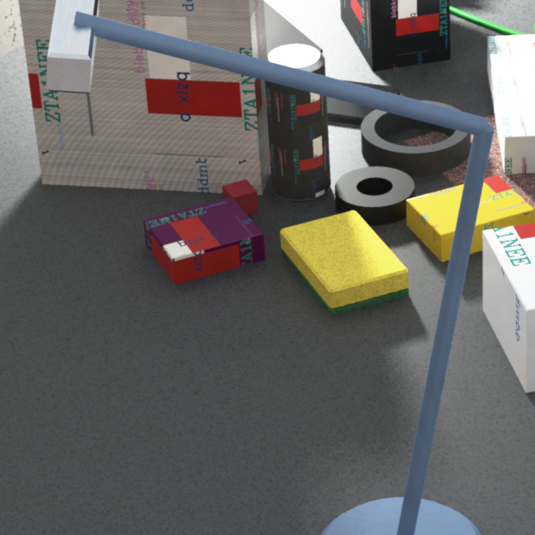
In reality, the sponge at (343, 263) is 0.08 m wide.
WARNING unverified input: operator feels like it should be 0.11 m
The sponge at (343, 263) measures 0.08 m across.
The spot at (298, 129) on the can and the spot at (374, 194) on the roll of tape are 0.1 m apart.
